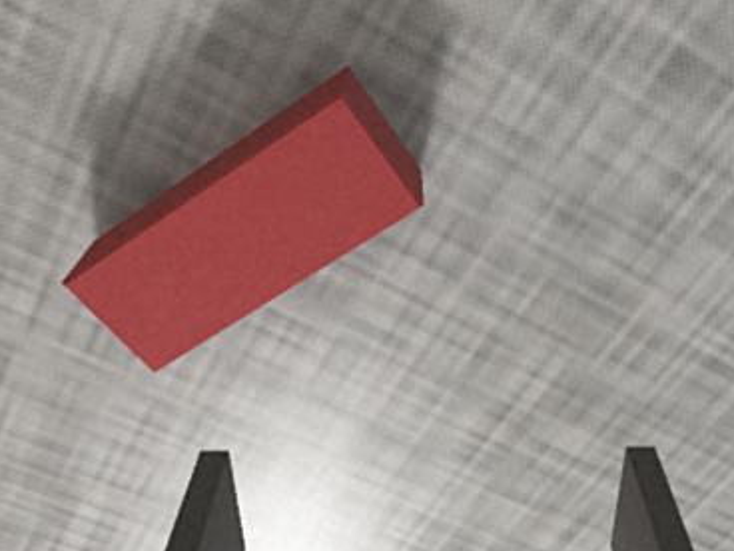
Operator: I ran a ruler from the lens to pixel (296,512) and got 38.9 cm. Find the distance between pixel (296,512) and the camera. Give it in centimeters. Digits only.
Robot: 38.9
